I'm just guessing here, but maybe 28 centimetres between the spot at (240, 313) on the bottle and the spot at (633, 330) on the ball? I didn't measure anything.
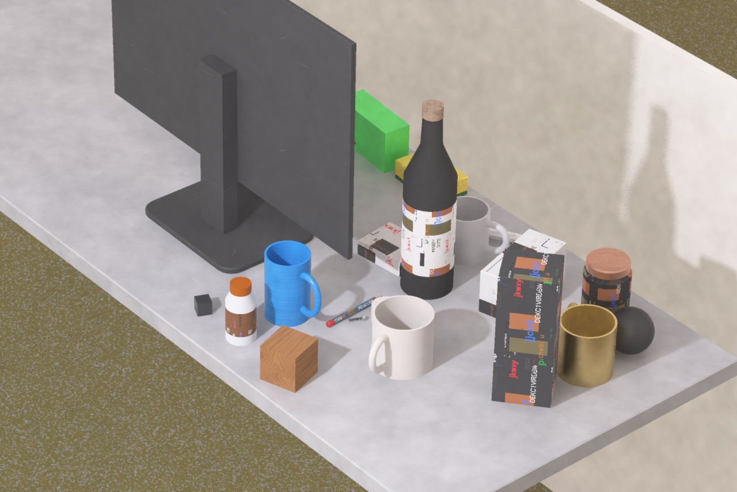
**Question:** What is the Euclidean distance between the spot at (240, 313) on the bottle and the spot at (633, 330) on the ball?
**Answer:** ~54 centimetres.

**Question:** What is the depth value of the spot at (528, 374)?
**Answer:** ~399 centimetres.

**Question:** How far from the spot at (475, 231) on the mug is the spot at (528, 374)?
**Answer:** ~34 centimetres.

